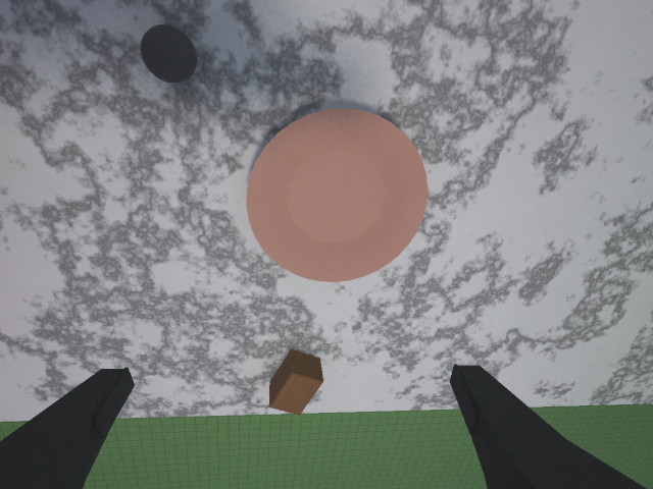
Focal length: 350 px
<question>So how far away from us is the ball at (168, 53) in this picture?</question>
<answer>25 centimeters</answer>
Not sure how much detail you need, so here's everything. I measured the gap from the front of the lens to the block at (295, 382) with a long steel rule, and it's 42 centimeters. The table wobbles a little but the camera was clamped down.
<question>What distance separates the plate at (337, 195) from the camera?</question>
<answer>36 centimeters</answer>
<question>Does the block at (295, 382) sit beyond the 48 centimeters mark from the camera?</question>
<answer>No</answer>
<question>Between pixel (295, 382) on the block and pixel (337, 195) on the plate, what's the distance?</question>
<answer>23 centimeters</answer>
